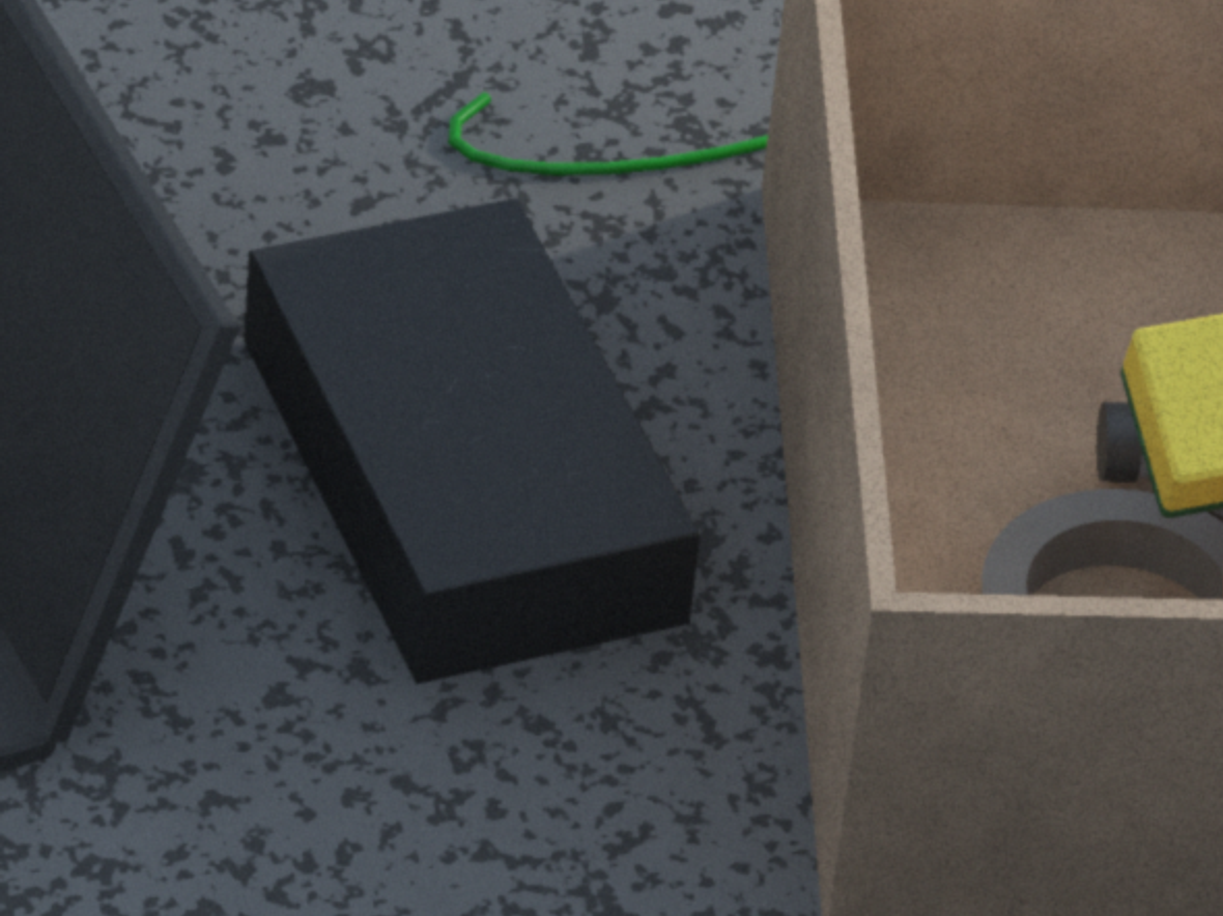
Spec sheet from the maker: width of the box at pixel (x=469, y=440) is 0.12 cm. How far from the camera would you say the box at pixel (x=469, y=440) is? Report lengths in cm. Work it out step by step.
0.12 cm can't be right, so I'll go by the picture.
Real size ≈ 11.6 cm
Opposite edges: (327, 508), (609, 366)
Size in pixels = √((609 - 327)² + (508 - 366)²) = 316 px
Focal length ≈ 7850 px
Distance from the camera = focal length · real size / size in pixels = 7850 · 11.6 / 316 = 288.2 cm
